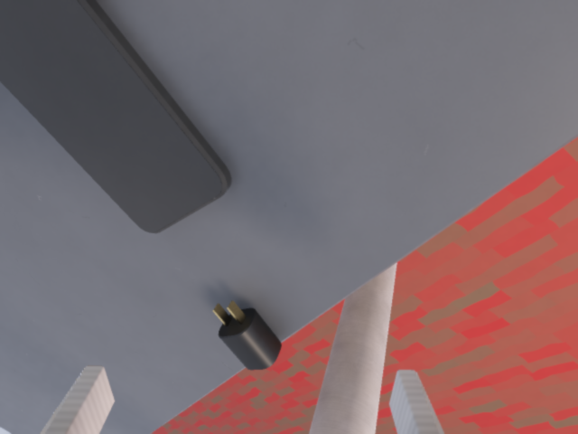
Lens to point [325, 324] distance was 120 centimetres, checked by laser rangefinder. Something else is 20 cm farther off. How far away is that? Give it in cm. 140 cm
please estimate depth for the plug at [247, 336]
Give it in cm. 16.4 cm
